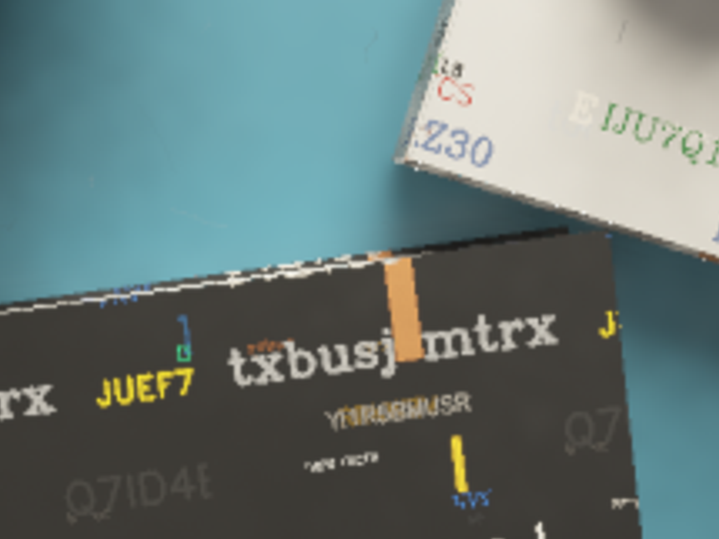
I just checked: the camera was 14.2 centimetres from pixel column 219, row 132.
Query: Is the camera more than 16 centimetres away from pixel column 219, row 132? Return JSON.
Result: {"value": false}
